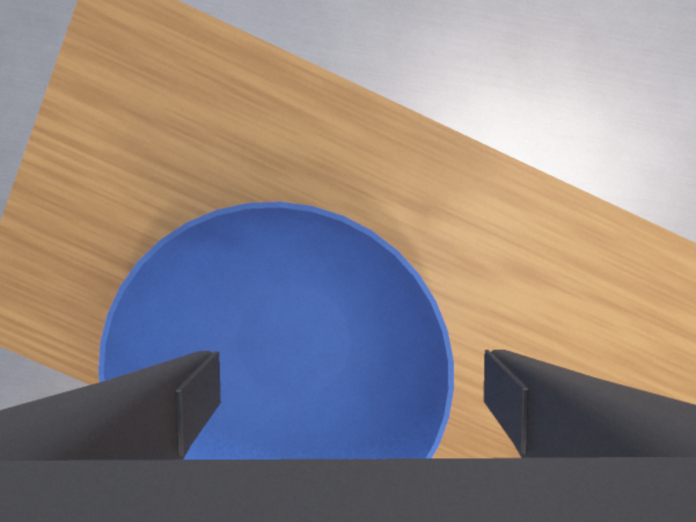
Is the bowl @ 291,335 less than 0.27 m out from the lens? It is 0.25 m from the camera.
Yes.
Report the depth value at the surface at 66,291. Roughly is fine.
About 0.25 m.
